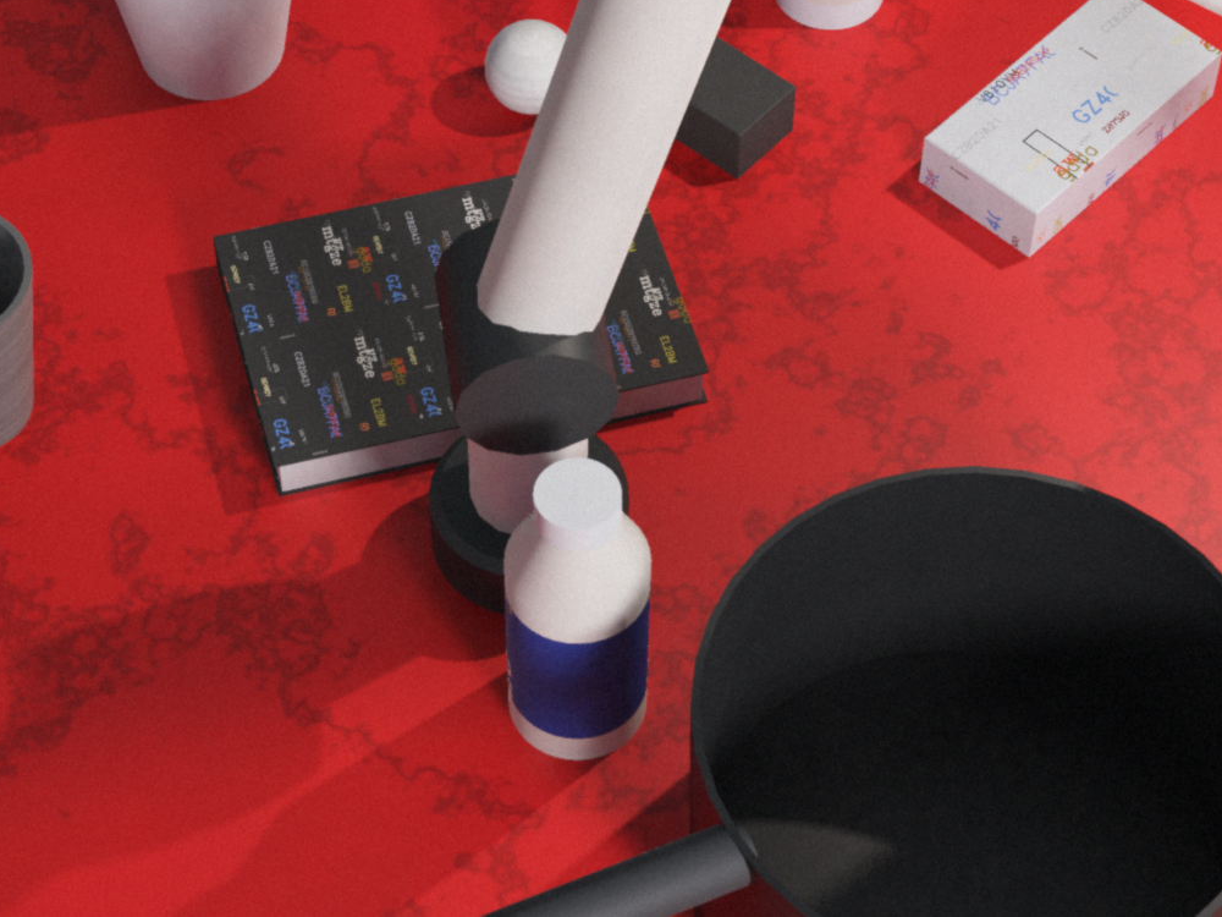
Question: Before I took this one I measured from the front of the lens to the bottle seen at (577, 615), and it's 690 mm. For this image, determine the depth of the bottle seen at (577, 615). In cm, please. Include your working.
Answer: Distance from the camera ~ 69.0 cm (given)
Answer: 69.0 cm
